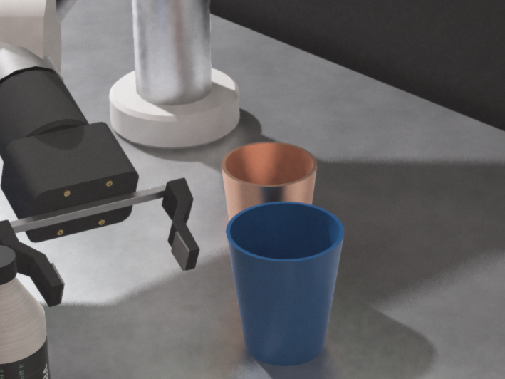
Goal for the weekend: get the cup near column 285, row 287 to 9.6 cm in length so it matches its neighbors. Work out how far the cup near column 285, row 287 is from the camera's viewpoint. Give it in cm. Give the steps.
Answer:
Real size: about 12.3 cm
Endpoints: (284, 201), (284, 365)
Size in pixels = 365 - 201 = 164 px
Focal length: about 1610 px
Distance from the camera = focal length * real size / size in pixels = 1610 * 12.3 / 164 = 120.8 cm
